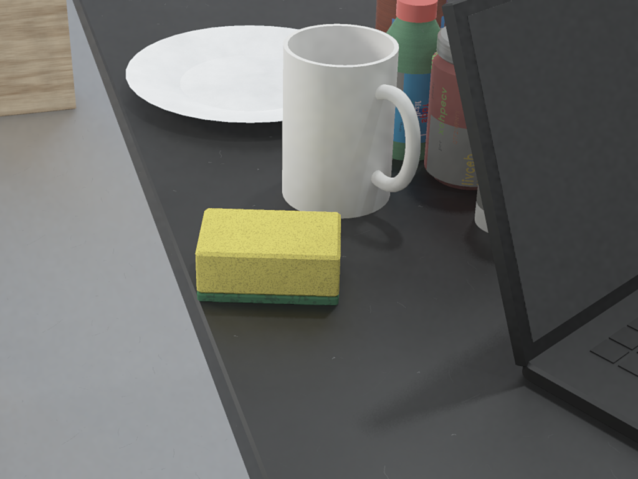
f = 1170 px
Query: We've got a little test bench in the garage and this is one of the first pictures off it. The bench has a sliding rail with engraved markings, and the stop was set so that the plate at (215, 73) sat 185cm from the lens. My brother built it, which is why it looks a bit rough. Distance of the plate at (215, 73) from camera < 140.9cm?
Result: Nope
